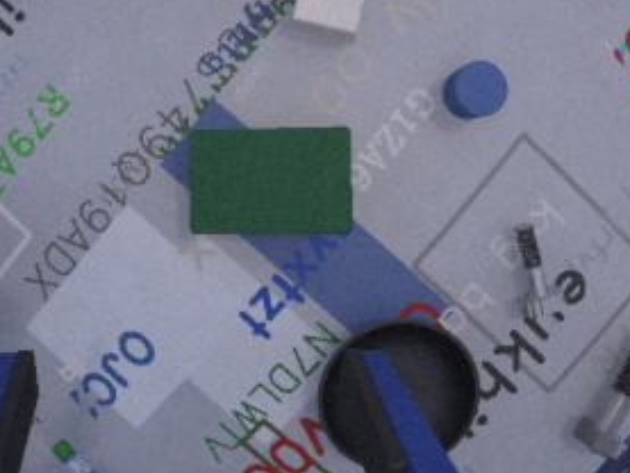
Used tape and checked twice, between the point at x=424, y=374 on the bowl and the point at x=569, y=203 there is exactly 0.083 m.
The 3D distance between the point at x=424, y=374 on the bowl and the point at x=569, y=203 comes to 0.083 m.
